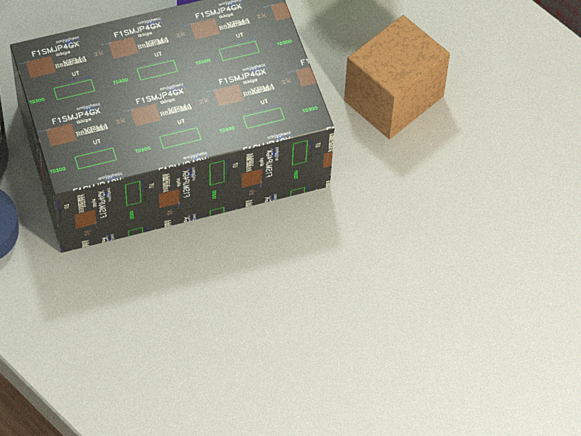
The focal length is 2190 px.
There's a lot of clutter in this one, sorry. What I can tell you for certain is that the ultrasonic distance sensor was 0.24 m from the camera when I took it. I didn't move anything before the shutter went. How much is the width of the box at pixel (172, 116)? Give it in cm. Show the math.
Distance from the camera: about 165.0 cm
Edge pixels: (31, 149), (316, 79)
Size in the image = sqrt((316 - 31)^2 + (149 - 79)^2) = 293 px
Physical size = distance from the camera * size in the image / focal length = 165.0 * 293 / 2190 = 22.1 cm
